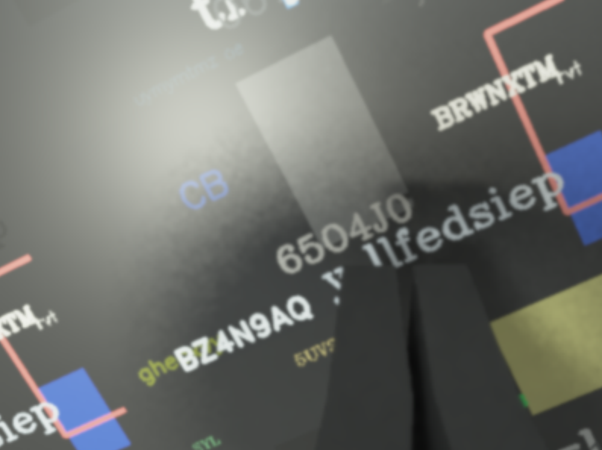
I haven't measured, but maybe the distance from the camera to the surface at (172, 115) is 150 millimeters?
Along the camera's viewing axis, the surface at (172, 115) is 111 millimeters out.
